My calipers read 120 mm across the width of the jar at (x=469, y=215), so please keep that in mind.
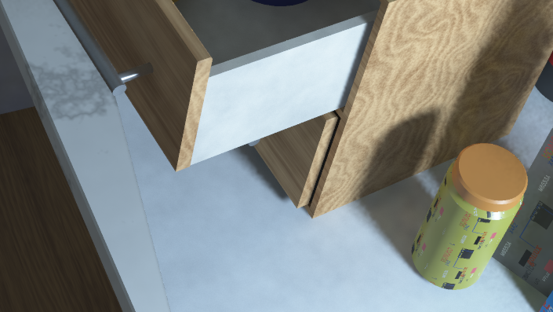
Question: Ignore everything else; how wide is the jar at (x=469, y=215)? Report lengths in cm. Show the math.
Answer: Physical span = 12.0 cm (your figure)
Answer: 12.0 cm
